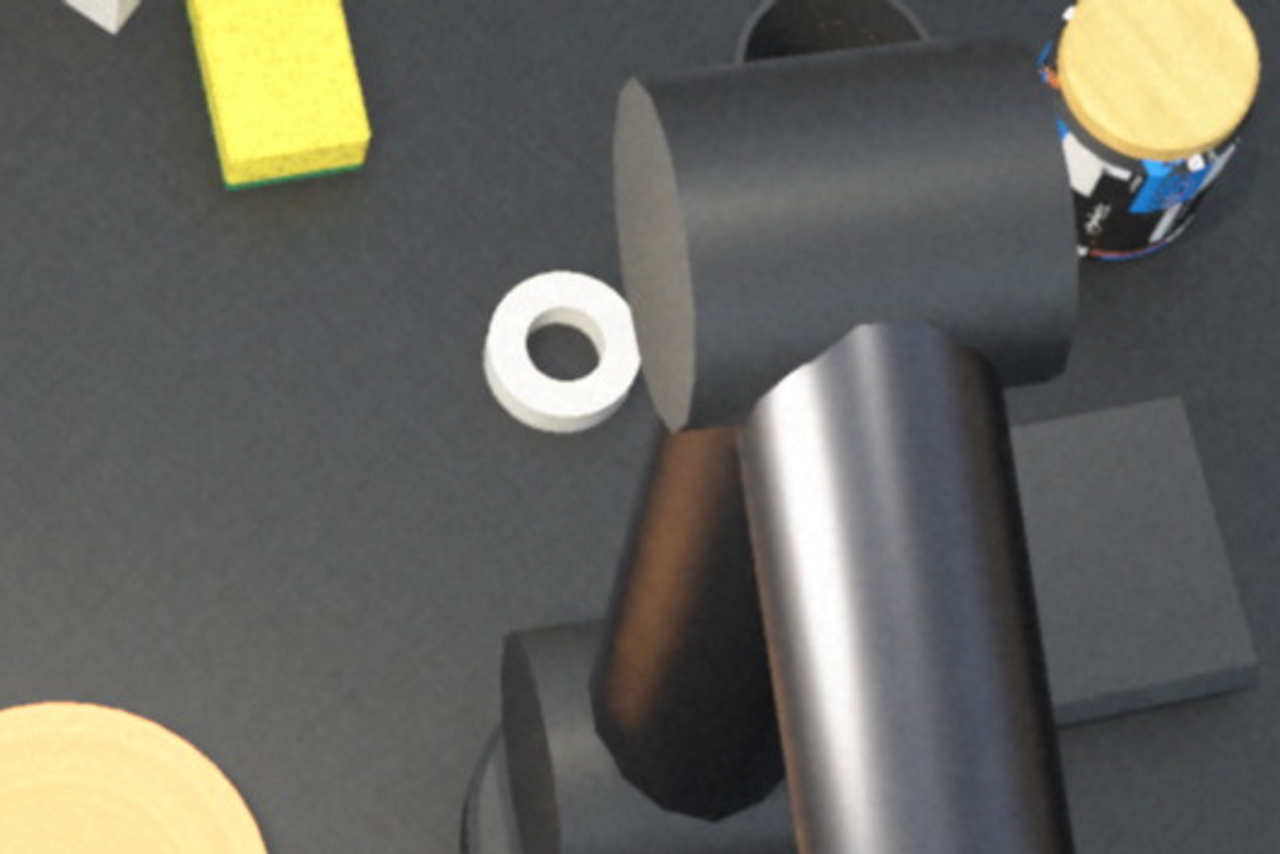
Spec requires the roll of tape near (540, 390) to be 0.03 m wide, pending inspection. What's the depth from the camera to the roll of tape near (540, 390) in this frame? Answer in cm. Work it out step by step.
Actual size ≈ 5.9 cm
Edges: (494, 318), (630, 386)
Size in the image = √((630 − 494)² + (386 − 318)²) = 152 px
Focal length ≈ 5500 px
Depth = focal length × actual size ÷ size in the image = 5500 × 5.9 ÷ 152 = 213.5 cm
